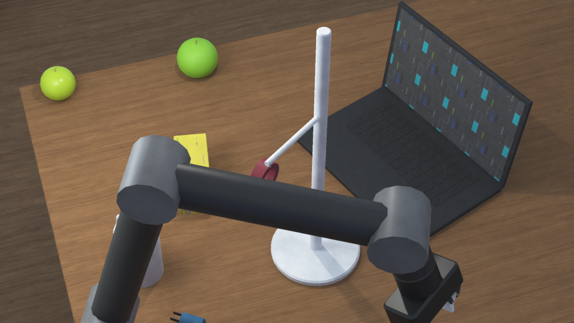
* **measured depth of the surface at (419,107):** 2.12 m
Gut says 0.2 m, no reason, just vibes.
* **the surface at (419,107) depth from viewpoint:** 2.12 m
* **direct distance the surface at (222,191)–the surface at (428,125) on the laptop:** 0.82 m
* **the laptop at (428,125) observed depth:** 2.12 m
